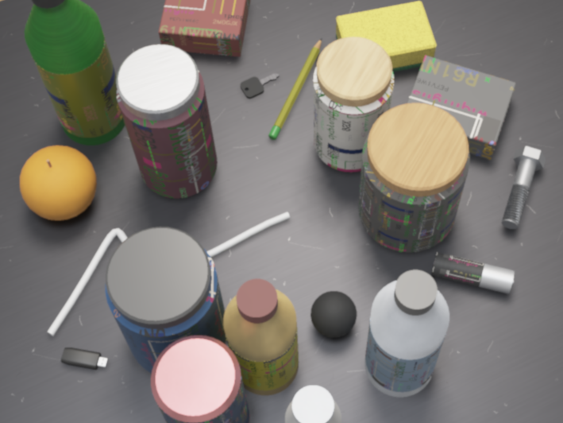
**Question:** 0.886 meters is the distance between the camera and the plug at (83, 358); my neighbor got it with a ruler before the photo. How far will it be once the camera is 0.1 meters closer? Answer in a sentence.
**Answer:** That comes to 0.786 meters.

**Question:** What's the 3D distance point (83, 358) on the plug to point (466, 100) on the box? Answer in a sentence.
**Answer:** It comes to 0.42 meters.

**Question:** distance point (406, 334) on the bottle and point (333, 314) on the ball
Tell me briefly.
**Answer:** 0.12 meters

